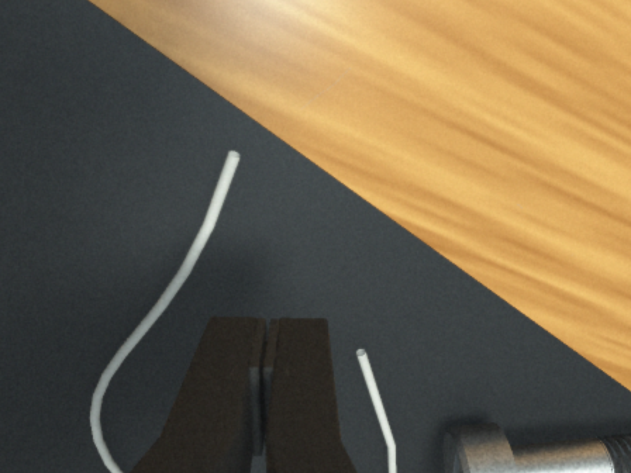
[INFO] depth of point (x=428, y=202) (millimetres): 168
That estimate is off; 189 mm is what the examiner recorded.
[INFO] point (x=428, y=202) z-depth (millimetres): 189
